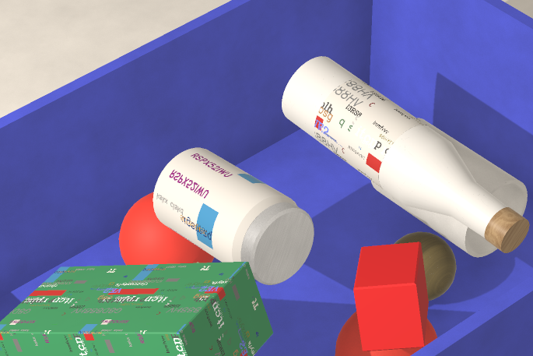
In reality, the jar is 7 centimetres wide.
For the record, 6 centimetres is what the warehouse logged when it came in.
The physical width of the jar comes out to 6 centimetres.
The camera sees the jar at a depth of 112 centimetres.
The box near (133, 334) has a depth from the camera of 103 centimetres.
